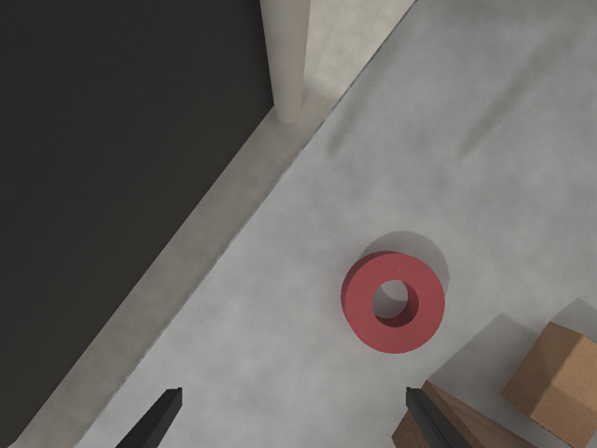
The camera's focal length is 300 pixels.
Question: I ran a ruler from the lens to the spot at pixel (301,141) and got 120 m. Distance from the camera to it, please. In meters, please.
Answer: That 120 m doesn't fit this picture. I'd estimate 1.077 m.

